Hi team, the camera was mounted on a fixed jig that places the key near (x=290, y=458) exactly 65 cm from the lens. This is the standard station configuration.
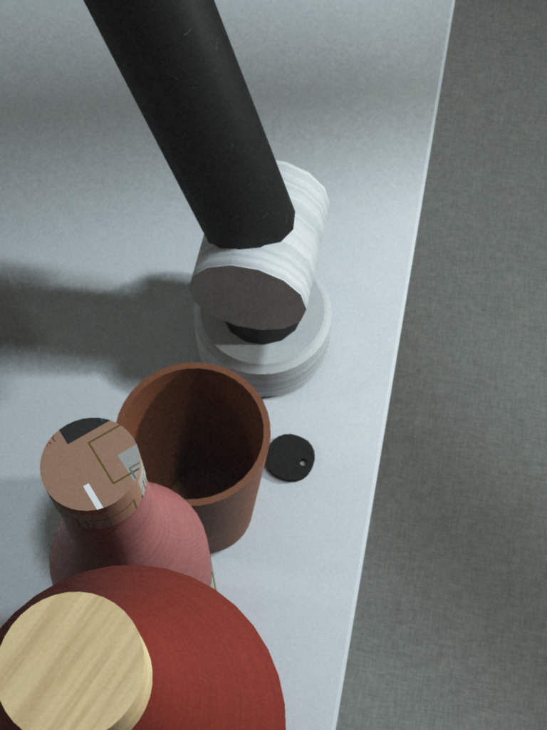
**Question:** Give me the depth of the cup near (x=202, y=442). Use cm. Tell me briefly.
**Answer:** The depth is 61.9 cm.

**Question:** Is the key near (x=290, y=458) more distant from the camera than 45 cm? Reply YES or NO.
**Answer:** YES.

